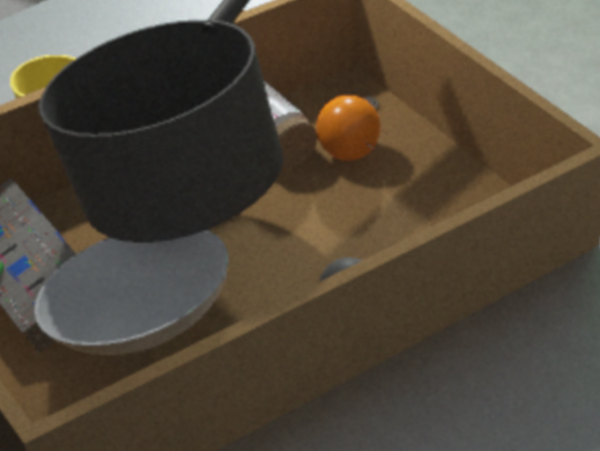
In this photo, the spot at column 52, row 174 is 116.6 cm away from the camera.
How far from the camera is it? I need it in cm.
The camera is 116.6 cm from the spot at column 52, row 174.
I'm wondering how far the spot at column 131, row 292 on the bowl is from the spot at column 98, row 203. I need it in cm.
Straight line: 6.9 cm.
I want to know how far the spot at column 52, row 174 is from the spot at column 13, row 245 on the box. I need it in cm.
It comes to 11.1 cm.
